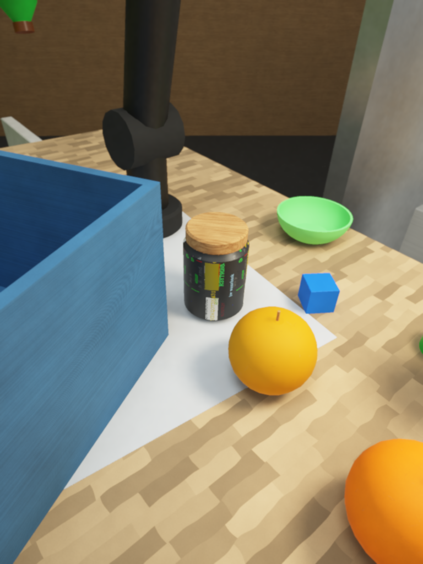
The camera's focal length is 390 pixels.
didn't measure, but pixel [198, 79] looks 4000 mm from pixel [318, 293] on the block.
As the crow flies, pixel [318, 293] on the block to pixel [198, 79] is 2856 mm.
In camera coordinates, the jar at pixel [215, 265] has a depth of 375 mm.
